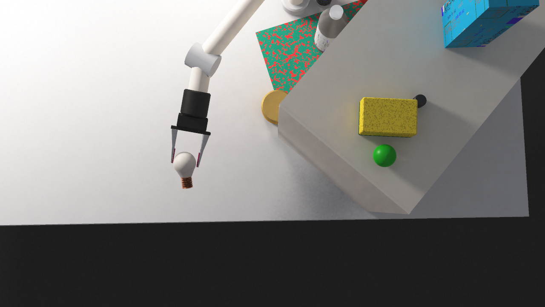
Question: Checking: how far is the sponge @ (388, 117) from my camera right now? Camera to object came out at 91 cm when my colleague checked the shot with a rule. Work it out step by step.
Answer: Depth = 91.0 cm (from the question)
Answer: 91.0 cm
